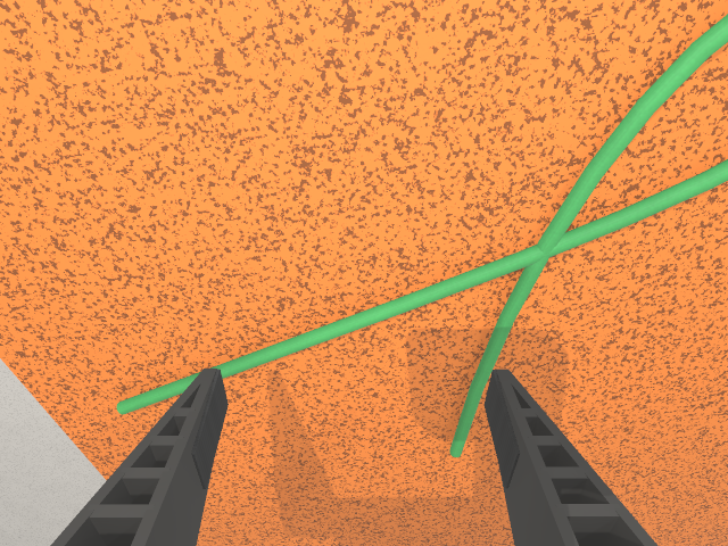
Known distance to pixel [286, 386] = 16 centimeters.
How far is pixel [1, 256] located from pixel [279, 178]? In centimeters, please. 7.5
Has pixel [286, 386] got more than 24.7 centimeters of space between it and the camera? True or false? false
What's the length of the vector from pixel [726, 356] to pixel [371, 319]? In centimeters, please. 11.6
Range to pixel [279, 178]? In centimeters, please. 11.5
